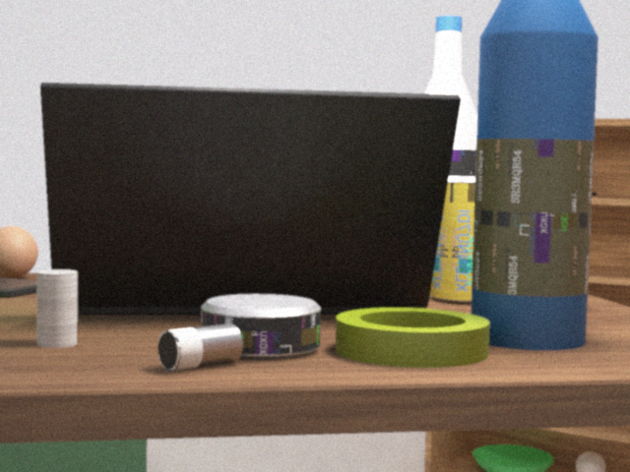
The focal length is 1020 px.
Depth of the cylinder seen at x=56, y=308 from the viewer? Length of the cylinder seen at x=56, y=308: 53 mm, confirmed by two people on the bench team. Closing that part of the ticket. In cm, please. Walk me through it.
Real span = 5.3 cm (as stated)
Opposite edges: (57, 269), (57, 347)
Span in pixels = 347 - 269 = 78 px
Distance = focal length * real span / span in pixels = 1020 * 5.3 / 78 = 69.3 cm
